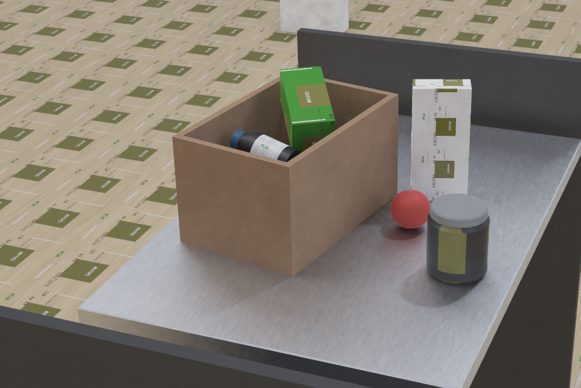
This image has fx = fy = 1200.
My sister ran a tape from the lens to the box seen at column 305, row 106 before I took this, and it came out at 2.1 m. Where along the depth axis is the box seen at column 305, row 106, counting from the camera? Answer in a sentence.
That's given as 2.1 m.
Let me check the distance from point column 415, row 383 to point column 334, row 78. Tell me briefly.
Straight line: 1.1 m.
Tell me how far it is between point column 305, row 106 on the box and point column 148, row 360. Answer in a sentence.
It comes to 0.7 m.
